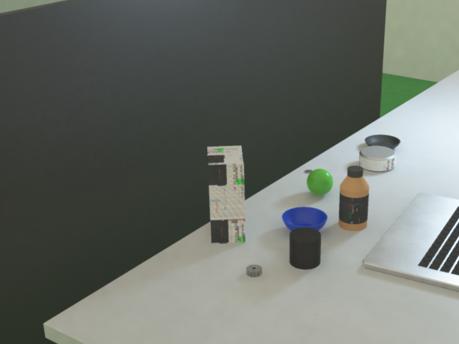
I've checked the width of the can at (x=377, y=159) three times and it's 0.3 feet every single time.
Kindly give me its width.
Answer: 0.3 feet
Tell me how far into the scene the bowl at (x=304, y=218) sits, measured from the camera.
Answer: 5.2 feet
